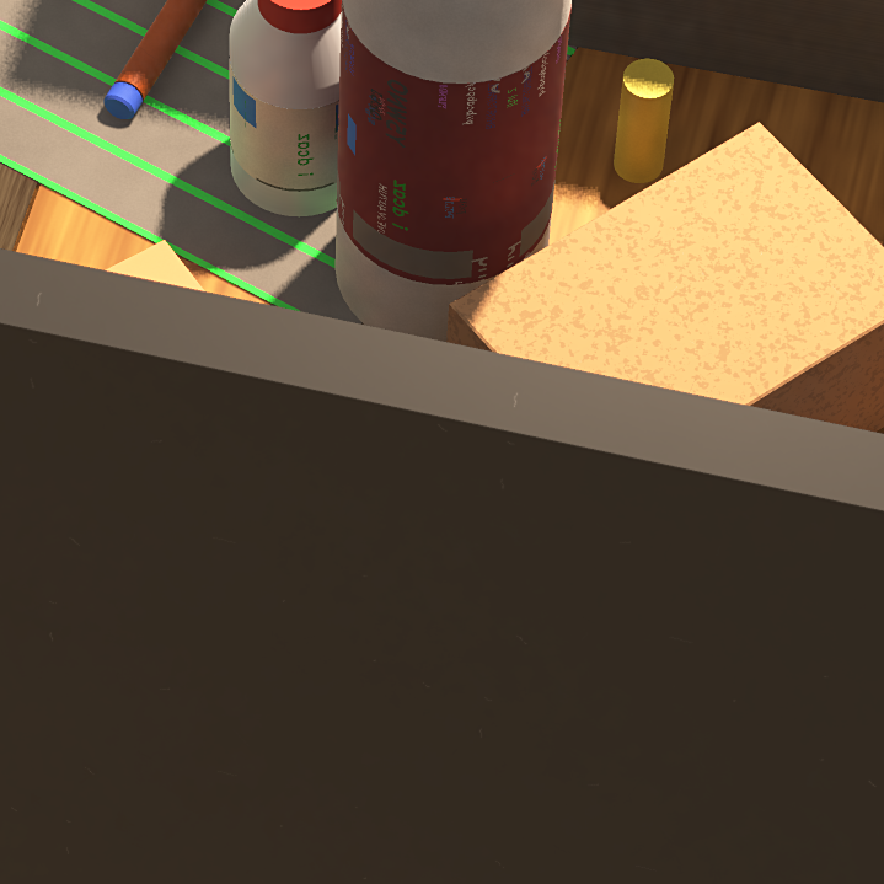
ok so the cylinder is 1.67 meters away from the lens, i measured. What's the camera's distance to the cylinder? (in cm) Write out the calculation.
Distance ≈ 167.0 cm, as given
Answer: 167.0 cm
